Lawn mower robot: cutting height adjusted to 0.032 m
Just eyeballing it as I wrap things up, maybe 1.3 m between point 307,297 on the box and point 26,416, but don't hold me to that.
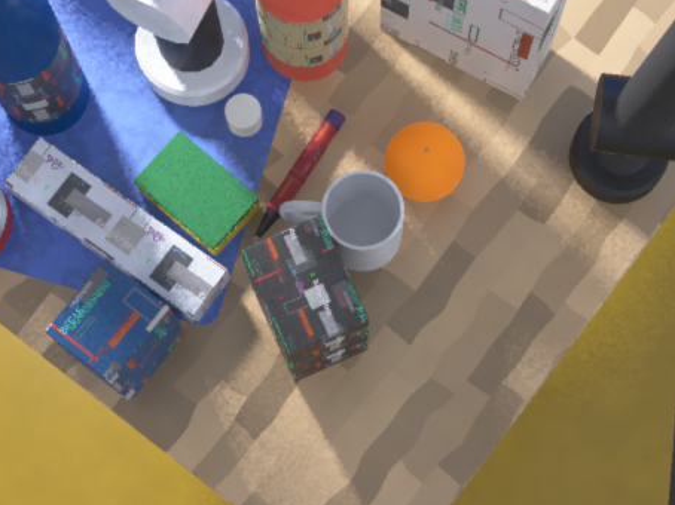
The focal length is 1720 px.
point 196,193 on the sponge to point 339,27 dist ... 0.2 m
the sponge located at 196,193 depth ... 1.5 m
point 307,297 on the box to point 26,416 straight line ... 1.1 m
